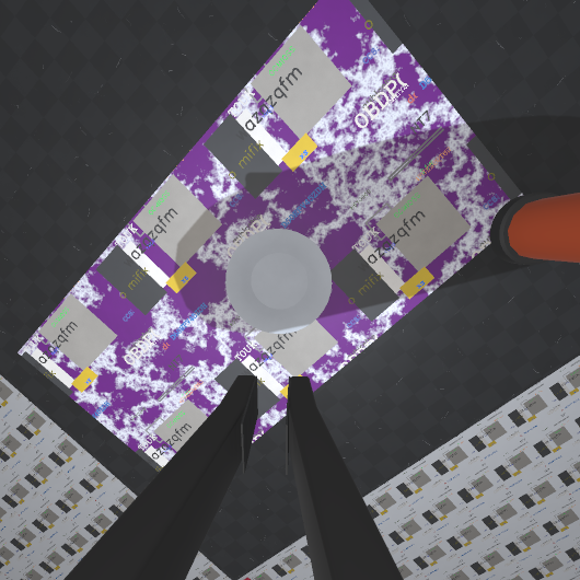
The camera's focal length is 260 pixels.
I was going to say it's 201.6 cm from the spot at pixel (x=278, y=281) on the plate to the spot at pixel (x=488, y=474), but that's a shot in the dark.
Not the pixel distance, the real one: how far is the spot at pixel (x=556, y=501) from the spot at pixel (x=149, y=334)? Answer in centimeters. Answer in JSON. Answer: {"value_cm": 196.4}
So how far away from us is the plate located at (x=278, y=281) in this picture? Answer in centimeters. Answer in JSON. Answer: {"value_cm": 36.9}
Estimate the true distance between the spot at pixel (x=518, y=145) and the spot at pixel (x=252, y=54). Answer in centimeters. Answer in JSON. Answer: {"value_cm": 35.1}
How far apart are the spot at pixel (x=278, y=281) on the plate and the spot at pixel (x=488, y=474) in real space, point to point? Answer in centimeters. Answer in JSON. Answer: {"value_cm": 156.9}
